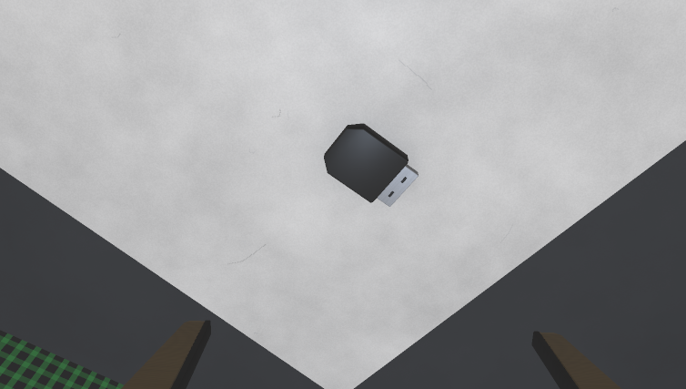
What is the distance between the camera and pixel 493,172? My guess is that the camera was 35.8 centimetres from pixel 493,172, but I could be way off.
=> I'd estimate 26.1 centimetres.
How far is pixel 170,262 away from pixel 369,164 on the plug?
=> I'd say 13 centimetres.
